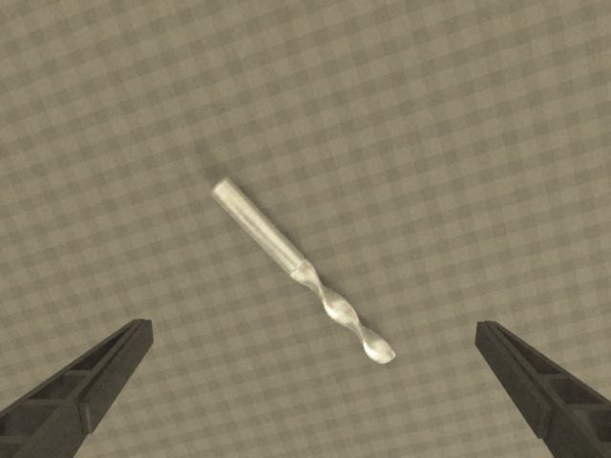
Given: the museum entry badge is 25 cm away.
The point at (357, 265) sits 19 cm from the camera.
